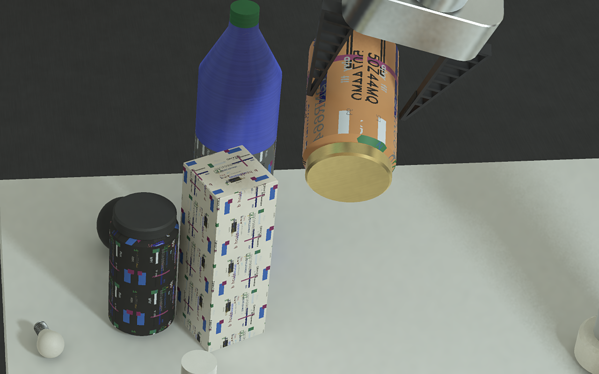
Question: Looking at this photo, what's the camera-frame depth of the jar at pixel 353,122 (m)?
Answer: 1.47 metres

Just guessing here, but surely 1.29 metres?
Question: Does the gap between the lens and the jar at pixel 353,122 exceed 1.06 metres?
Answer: yes

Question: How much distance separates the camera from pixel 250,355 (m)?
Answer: 1.76 metres

